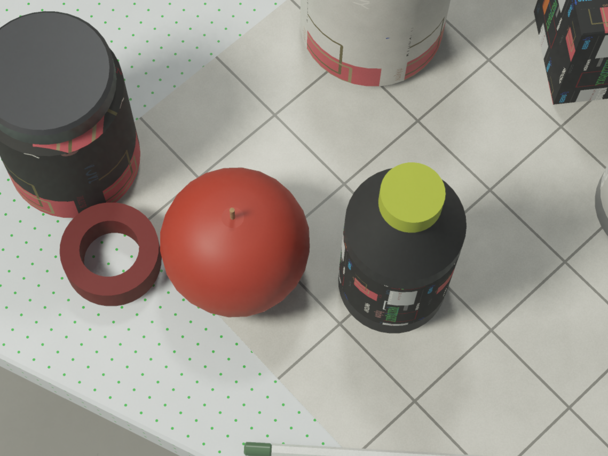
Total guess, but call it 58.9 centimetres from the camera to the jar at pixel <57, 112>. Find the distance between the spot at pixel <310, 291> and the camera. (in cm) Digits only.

75.2

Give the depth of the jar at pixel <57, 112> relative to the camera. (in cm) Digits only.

66.6

